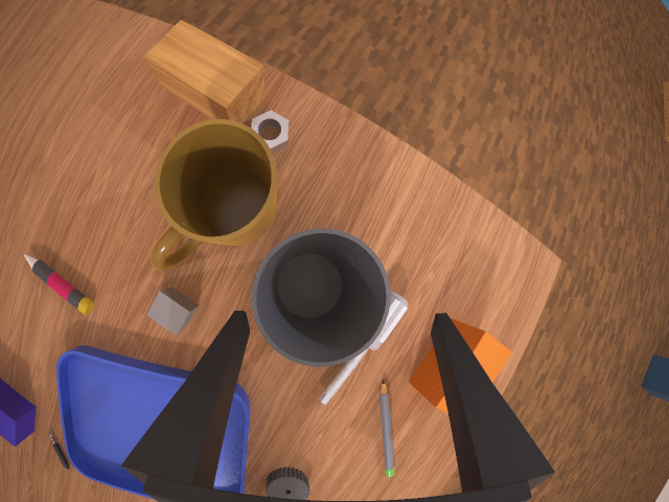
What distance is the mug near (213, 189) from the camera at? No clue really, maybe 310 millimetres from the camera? 272 millimetres
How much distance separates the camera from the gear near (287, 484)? 269 millimetres
